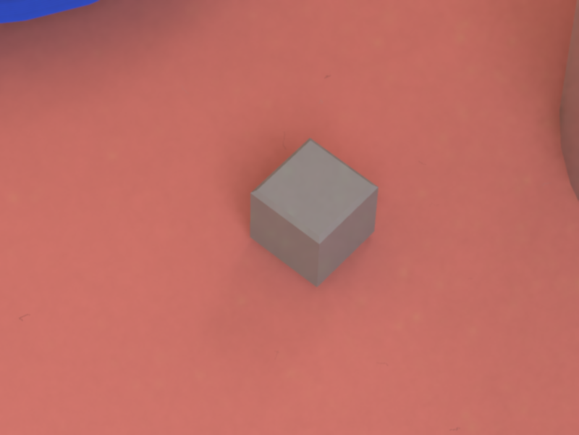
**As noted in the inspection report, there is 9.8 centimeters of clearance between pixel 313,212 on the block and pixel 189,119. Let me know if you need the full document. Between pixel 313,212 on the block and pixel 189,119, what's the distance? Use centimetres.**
9.8 centimeters.

